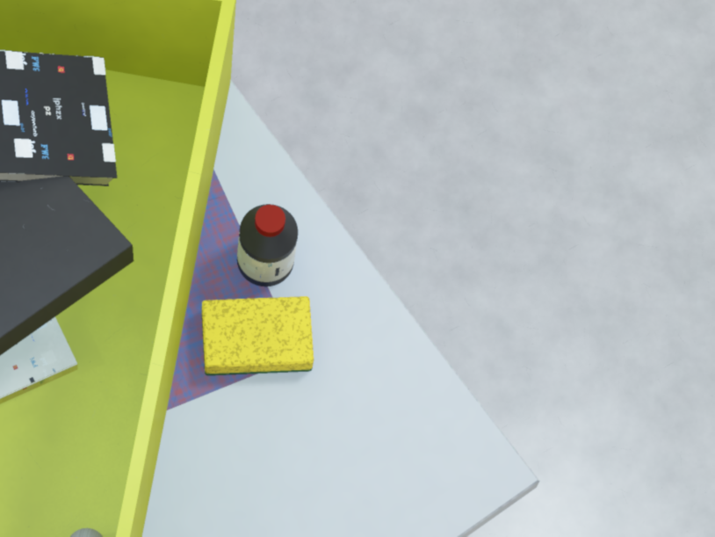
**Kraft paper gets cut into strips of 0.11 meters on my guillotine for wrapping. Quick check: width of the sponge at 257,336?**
approximately 0.08 meters

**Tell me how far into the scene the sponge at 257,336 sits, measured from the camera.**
approximately 2.67 meters

